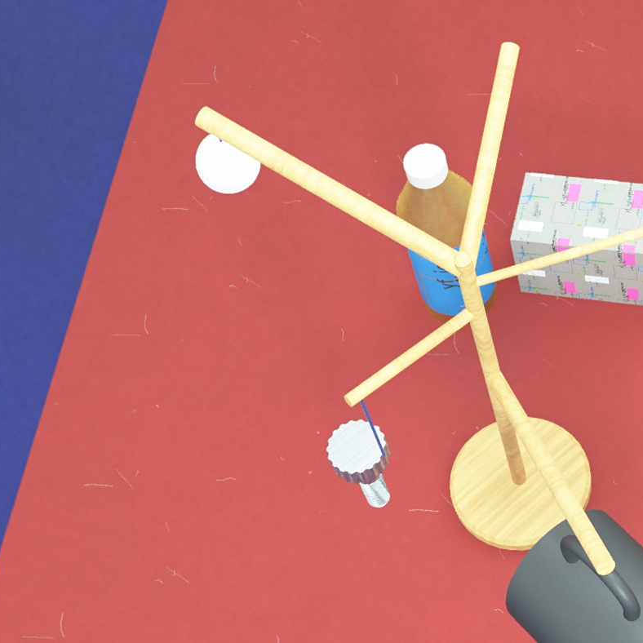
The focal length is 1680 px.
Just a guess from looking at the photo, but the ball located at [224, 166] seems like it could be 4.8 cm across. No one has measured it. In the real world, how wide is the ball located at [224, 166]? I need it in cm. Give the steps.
Distance from the camera ≈ 103.4 cm
Edge pixels: (197, 153), (250, 184)
Size in the image = √((250 - 197)² + (184 - 153)²) = 61 px
Physical size = distance from the camera × size in the image / focal length = 103.4 × 61 / 1680 = 3.8 cm
